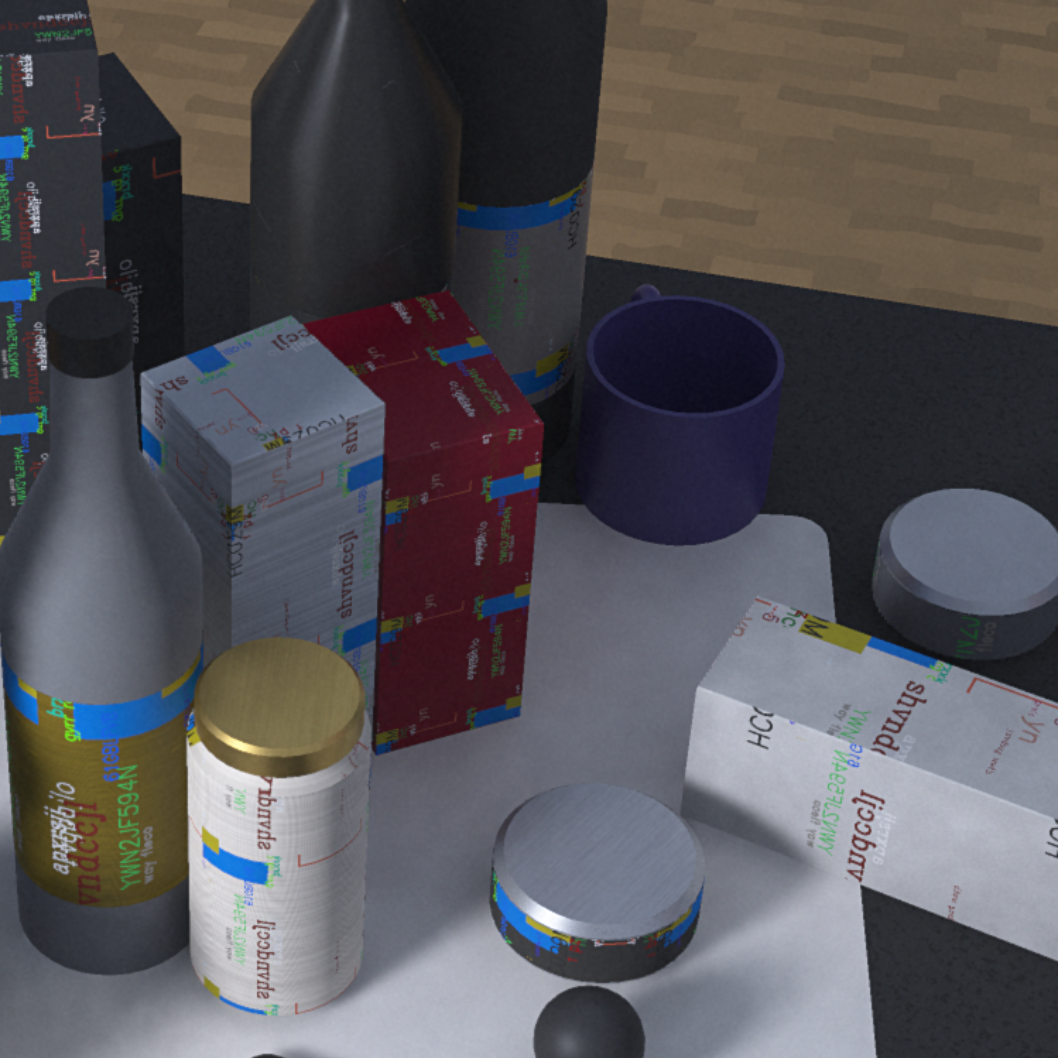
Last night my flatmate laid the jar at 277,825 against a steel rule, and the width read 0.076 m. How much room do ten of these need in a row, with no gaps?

0.76 m.

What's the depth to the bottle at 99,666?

1.309 m.

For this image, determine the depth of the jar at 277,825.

1.331 m.

